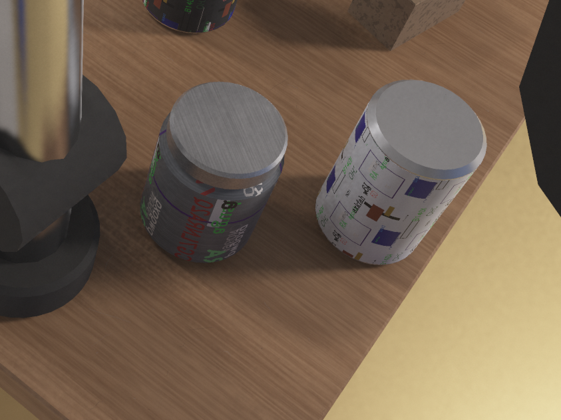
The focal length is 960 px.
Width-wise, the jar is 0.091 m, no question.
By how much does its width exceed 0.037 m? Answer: 0.054 m
